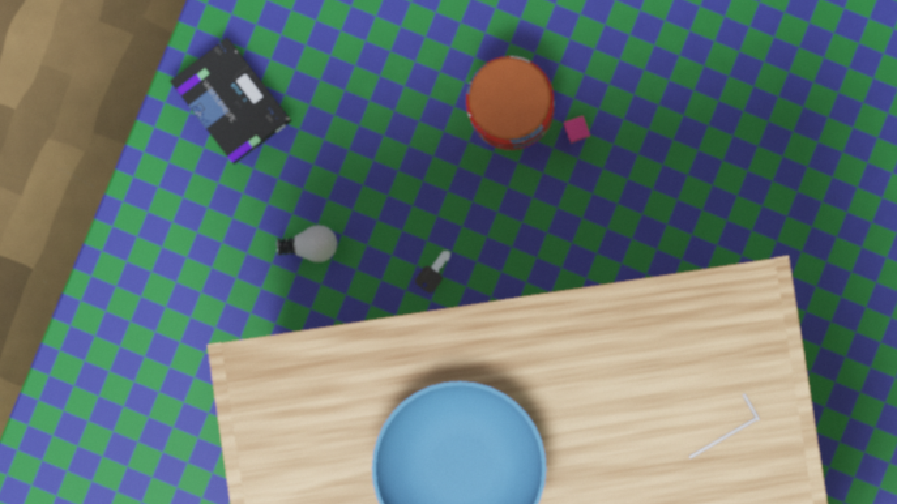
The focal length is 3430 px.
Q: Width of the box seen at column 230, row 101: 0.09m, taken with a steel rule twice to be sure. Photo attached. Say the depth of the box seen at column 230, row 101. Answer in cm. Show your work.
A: True size ≈ 9.0 cm, as given
Edge pixels: (201, 123), (259, 78)
Size in the image = sqrt((259 - 201)^2 + (123 - 78)^2) = 73 px
Distance = focal length * true size / size in the image = 3430 * 9.0 / 73 = 422.9 cm
